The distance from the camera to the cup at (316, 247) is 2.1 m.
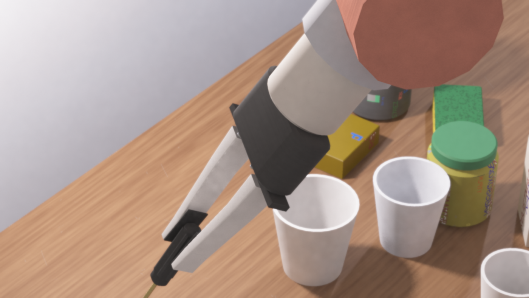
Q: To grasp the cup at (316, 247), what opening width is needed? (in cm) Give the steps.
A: Distance ≈ 210.0 cm (as stated)
Opposite edges: (274, 219), (349, 239)
Size in the image = √((349 - 274)² + (239 - 219)²) = 78 px
Focal length ≈ 1580 px
Real size = distance × size in the image / focal length = 210.0 × 78 / 1580 = 10.4 cm
